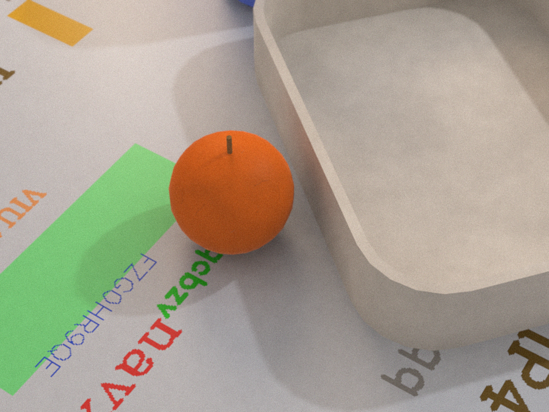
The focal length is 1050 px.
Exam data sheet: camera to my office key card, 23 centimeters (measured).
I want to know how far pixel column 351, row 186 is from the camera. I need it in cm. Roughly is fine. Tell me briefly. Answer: 55 centimeters, roughly.
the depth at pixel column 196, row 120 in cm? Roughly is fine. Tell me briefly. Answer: I'd say 59 centimeters.
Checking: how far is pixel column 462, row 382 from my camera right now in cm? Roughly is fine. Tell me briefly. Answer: It's about 48 centimeters away.
